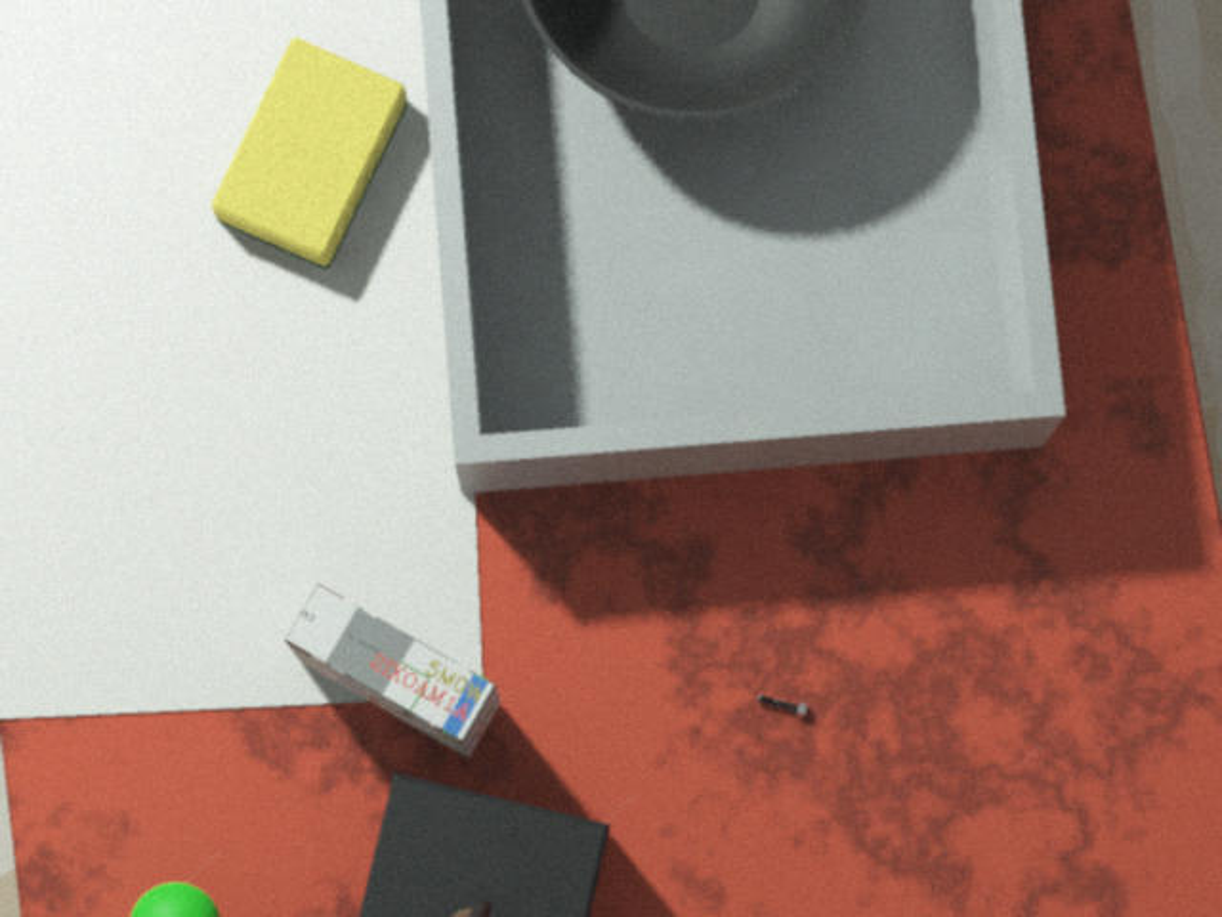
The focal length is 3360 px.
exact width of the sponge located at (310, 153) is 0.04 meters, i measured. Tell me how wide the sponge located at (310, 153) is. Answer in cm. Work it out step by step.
Actual size ≈ 4.0 cm (given)
Answer: 4.0 cm
